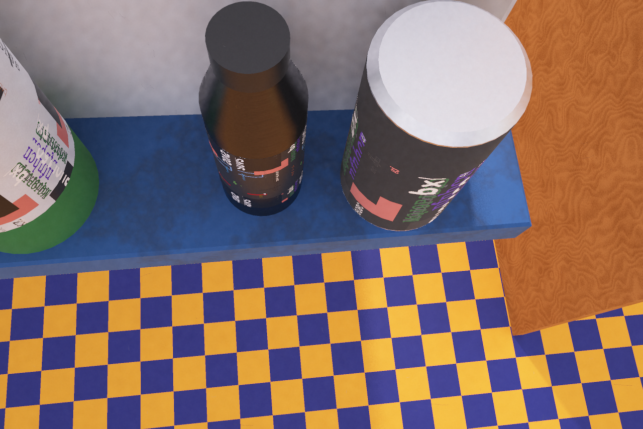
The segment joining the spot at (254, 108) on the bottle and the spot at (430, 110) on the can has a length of 6.7 cm.
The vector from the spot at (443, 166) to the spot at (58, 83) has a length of 20.5 cm.
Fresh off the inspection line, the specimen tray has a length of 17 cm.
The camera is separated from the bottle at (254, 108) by 22.1 cm.
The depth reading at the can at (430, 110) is 21.6 cm.
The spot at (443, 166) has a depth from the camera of 23.5 cm.
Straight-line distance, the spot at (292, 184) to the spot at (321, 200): 3.6 cm.
